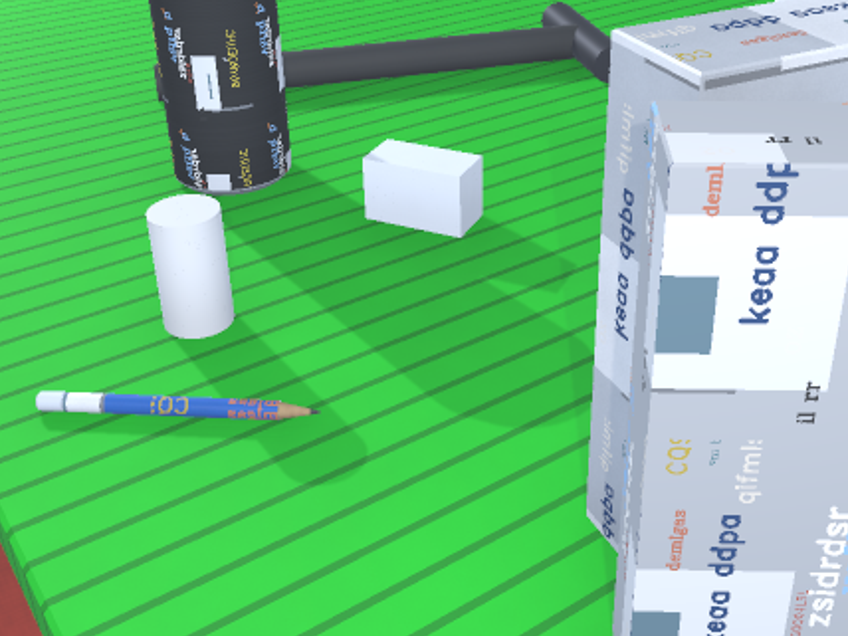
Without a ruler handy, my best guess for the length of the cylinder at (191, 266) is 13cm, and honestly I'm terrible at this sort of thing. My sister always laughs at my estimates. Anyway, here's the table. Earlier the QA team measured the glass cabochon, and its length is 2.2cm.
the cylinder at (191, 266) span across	3cm
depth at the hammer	75.9cm
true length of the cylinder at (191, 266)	6.3cm
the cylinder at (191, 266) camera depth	46.1cm
